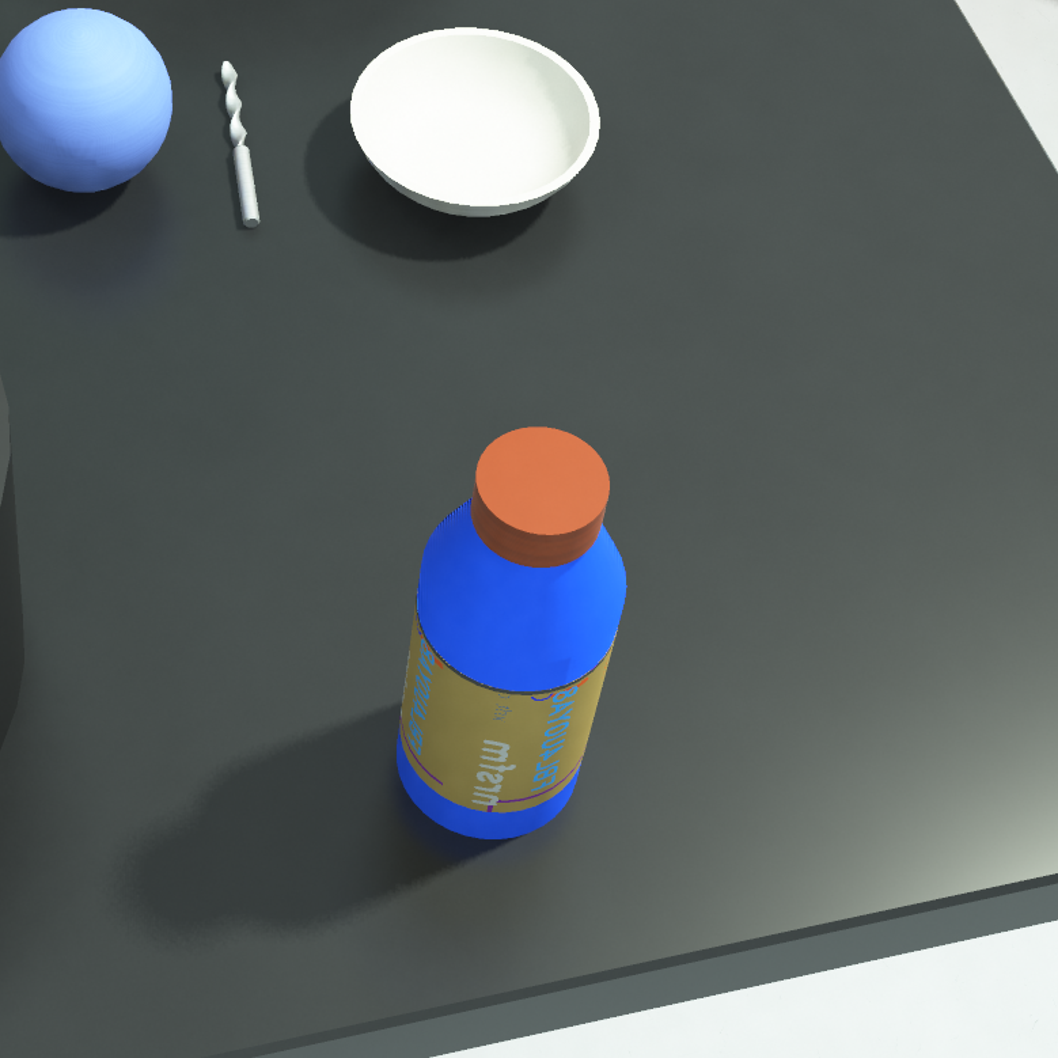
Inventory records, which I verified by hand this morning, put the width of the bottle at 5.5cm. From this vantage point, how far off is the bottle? ~62cm
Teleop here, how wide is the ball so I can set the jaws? ~6.5cm
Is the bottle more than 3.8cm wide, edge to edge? yep
